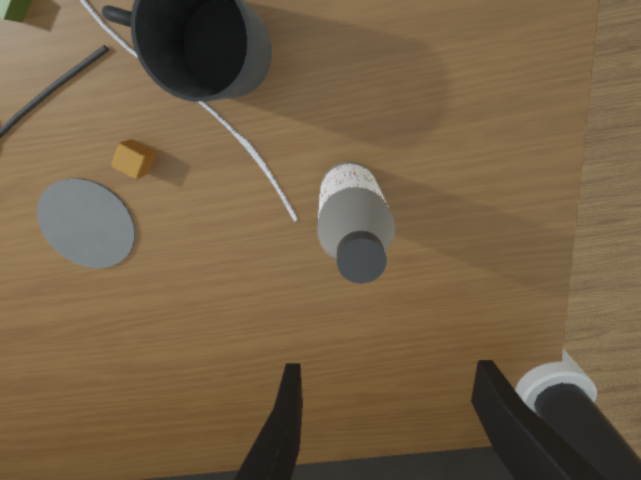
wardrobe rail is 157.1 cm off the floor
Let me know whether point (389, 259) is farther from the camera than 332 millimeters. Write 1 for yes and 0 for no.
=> 1
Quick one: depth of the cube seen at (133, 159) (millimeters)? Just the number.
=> 344
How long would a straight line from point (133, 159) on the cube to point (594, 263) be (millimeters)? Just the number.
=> 1351
